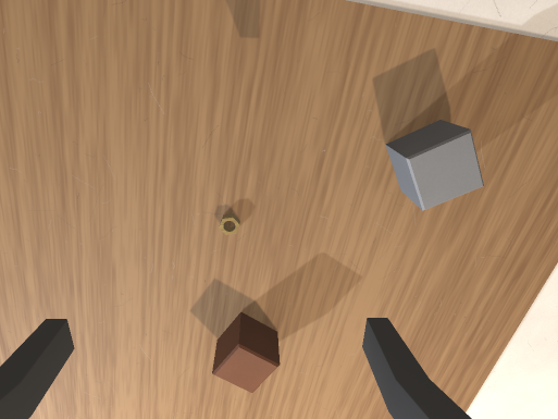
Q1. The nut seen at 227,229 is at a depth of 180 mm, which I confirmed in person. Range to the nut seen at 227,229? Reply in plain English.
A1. It's 180 mm away.

